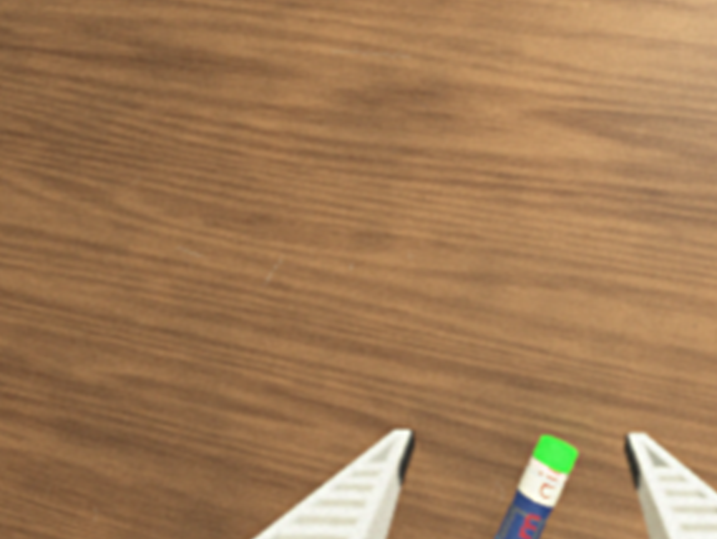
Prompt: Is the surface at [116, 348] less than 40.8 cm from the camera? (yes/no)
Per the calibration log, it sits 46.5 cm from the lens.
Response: no

